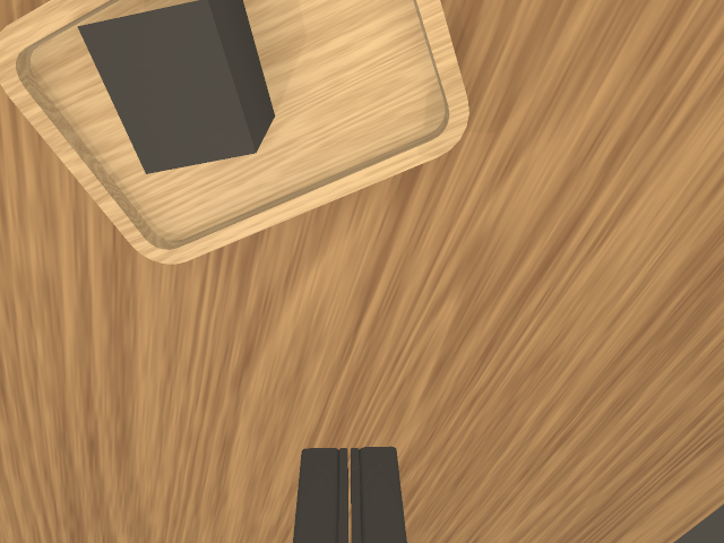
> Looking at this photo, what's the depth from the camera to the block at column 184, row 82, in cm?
12.5 centimeters
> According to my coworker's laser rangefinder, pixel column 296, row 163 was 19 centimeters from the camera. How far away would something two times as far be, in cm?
38 centimeters
